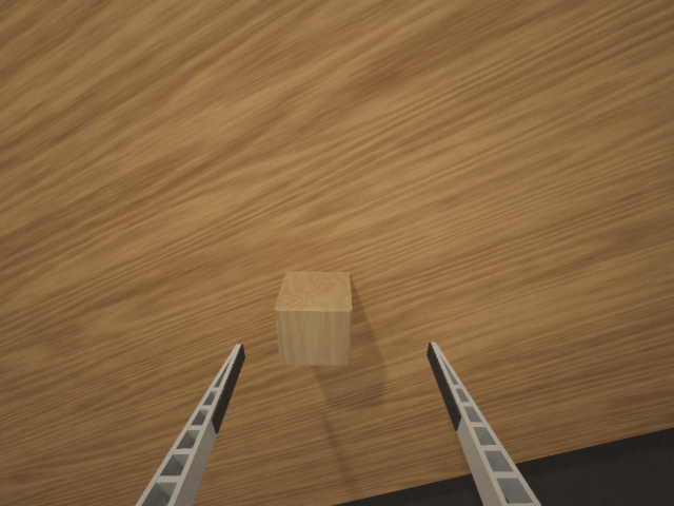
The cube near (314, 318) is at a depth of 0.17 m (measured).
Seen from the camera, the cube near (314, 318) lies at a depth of 0.17 m.
